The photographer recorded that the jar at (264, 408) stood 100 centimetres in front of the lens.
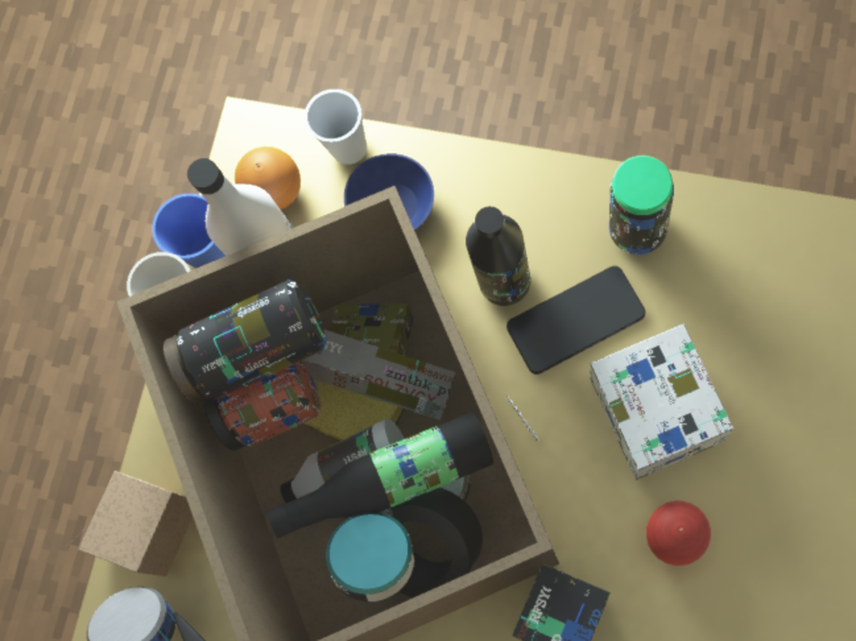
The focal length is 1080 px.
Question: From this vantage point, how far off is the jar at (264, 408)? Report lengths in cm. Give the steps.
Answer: Distance from the camera ≈ 100.0 cm, as given
There's nothing to calculate: the depth is 100.0 cm.
